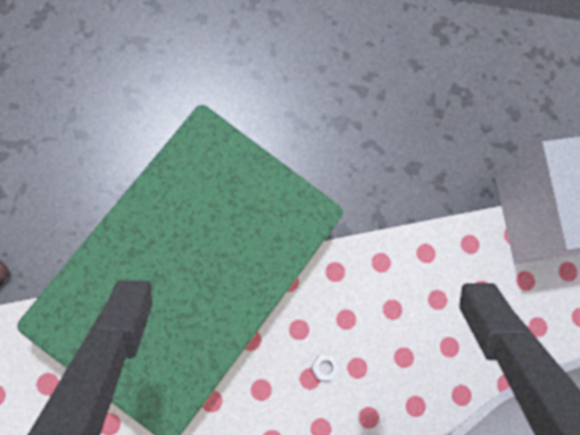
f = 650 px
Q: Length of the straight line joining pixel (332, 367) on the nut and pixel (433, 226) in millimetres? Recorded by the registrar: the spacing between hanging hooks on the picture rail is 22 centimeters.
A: Approximately 77 millimetres
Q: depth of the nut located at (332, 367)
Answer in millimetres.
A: Approximately 269 millimetres
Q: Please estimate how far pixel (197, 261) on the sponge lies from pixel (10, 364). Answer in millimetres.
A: Approximately 87 millimetres
